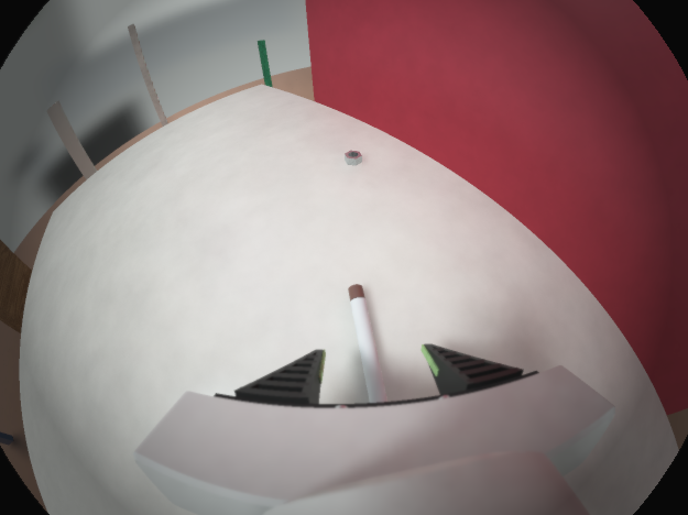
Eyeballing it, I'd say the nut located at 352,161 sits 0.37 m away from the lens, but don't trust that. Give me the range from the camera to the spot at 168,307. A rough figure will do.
0.18 m.
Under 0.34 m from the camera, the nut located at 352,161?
Yes.
